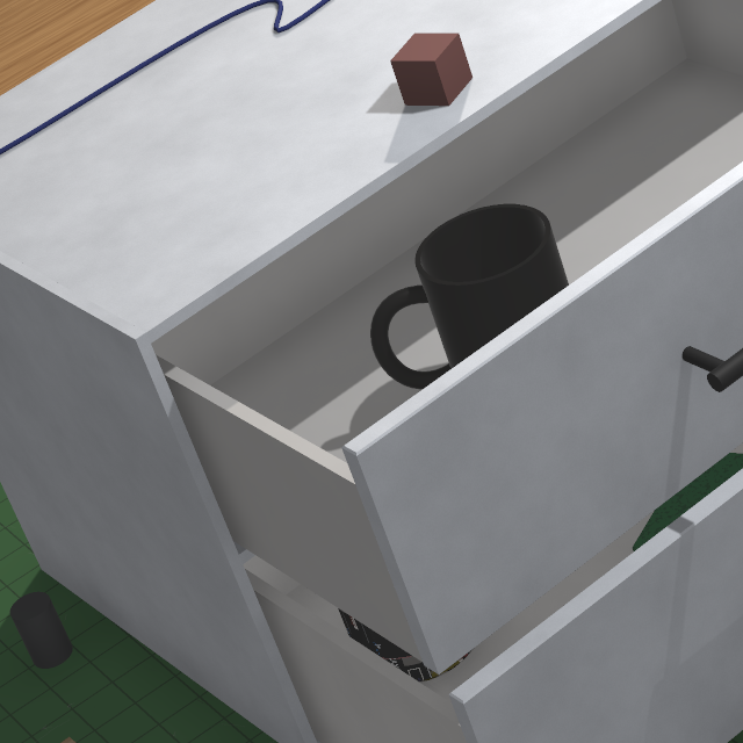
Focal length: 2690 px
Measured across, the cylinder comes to 3cm.
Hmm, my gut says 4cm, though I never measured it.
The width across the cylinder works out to 3cm.
